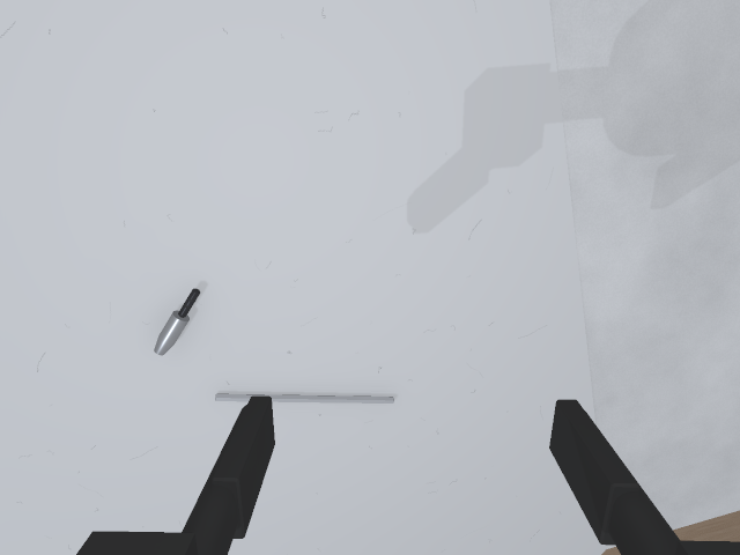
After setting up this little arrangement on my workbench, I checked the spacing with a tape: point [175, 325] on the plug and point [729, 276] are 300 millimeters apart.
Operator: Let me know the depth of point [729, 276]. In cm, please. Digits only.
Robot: 25.9
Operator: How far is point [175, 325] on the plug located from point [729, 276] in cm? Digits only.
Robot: 30
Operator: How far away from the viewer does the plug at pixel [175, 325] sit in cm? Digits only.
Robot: 21.7
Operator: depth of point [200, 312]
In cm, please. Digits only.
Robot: 22.5
